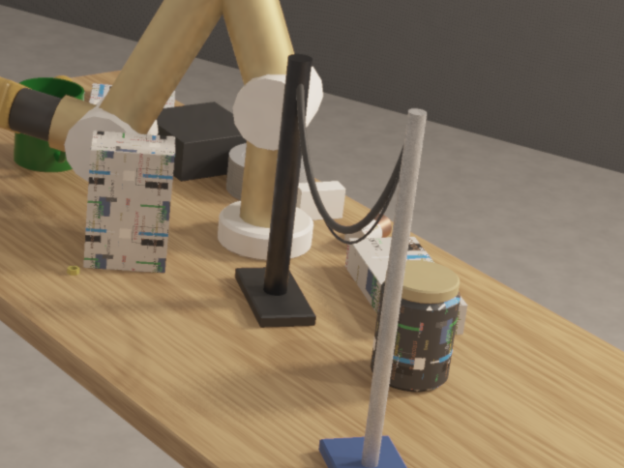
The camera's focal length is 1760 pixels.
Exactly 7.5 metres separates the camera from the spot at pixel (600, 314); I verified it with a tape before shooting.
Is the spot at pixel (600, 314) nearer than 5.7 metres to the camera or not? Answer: No
